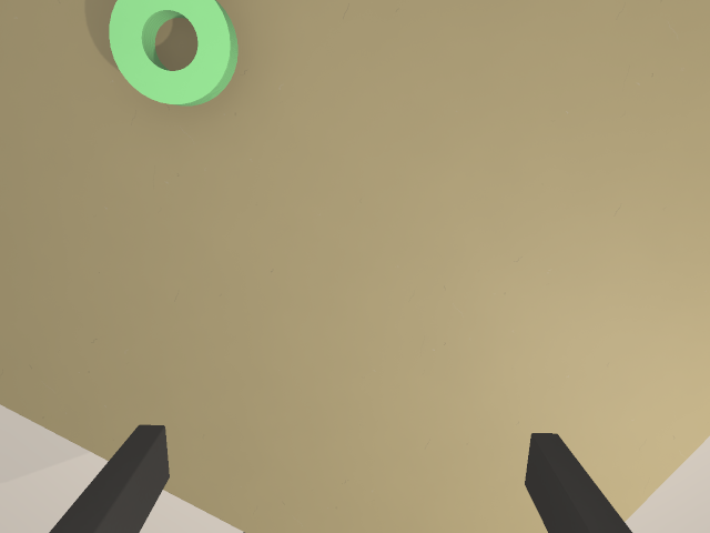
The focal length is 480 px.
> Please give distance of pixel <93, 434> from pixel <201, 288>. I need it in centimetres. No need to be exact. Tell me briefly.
It's about 15 cm.
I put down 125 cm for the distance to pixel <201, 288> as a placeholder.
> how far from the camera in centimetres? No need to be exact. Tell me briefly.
34 cm.
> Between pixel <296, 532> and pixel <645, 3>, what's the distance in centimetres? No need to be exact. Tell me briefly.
It comes to 44 cm.
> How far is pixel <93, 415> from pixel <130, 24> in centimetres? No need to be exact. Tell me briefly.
27 cm
